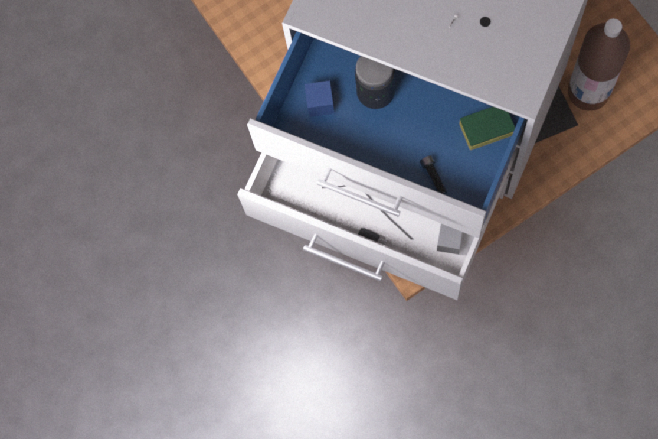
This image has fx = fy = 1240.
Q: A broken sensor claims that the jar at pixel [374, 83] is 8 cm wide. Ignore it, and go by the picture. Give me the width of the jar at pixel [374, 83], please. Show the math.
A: Depth ≈ 215.5 cm
Edges: (356, 82), (394, 82)
Size in pixels = 394 − 356 = 38 px
Real size = depth × size in pixels ÷ focal length = 215.5 × 38 ÷ 1240 = 6.6 cm
